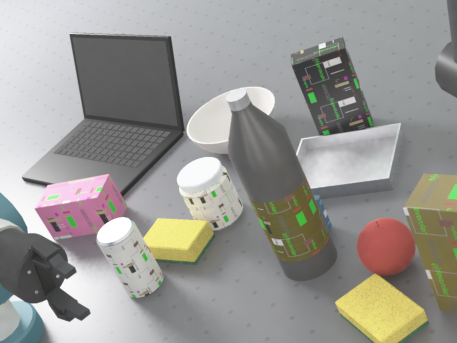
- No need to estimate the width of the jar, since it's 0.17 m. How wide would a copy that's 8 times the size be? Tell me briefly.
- Going by the figure you gave, it's 1.36 m.
